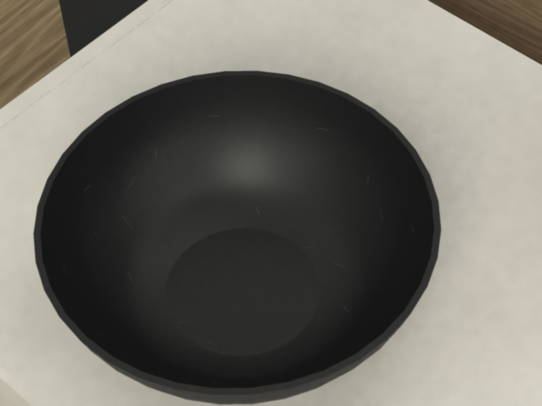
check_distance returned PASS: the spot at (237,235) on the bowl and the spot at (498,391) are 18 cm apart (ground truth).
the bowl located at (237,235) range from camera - 78.9 cm
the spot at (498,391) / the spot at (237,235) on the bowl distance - 18 cm
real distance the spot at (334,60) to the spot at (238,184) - 13.6 cm
